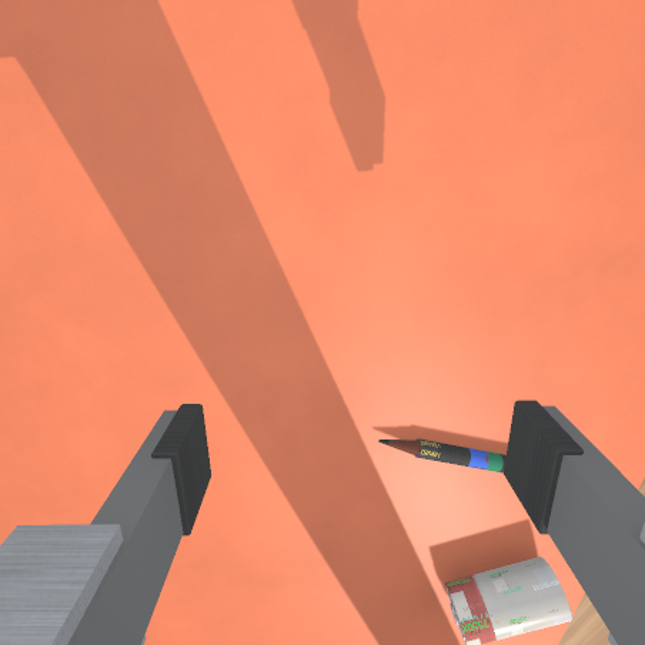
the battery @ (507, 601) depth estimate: 24 cm
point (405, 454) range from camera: 23.1 cm
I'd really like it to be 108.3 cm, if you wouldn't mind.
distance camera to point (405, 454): 23.1 cm
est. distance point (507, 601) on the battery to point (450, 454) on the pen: 9.8 cm
